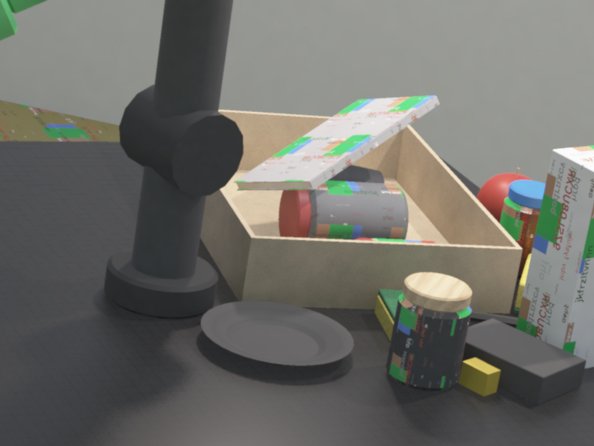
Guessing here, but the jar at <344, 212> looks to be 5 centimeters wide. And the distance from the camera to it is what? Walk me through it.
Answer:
Physical span ≈ 6.4 cm
Edges: (342, 239), (345, 182)
Span in the image = √((345 - 342)² + (239 - 182)²) = 57 px
Focal length ≈ 2260 px
Depth = focal length × physical span / span in the image = 2260 × 6.4 / 57 = 253.8 cm
